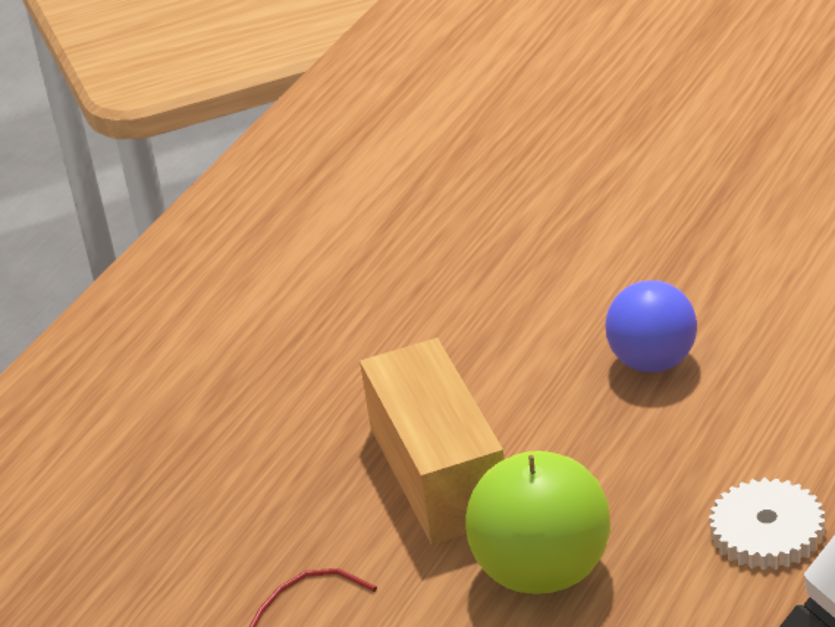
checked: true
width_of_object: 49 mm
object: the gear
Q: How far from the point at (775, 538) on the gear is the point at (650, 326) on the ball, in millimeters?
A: 131 mm
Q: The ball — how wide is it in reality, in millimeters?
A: 43 mm
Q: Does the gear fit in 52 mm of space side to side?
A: yes
